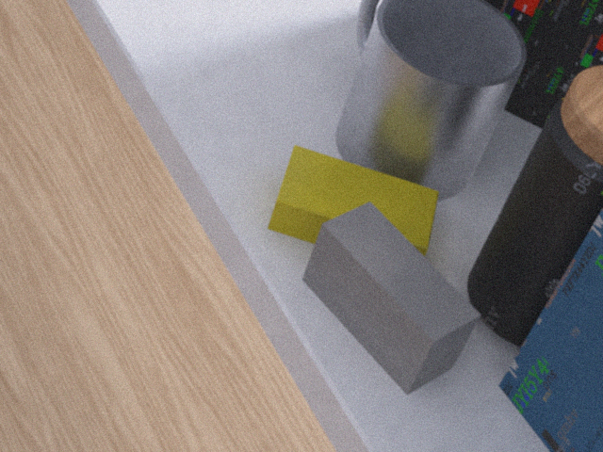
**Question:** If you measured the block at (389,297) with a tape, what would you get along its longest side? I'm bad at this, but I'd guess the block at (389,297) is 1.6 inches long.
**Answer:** Around 3.7 inches

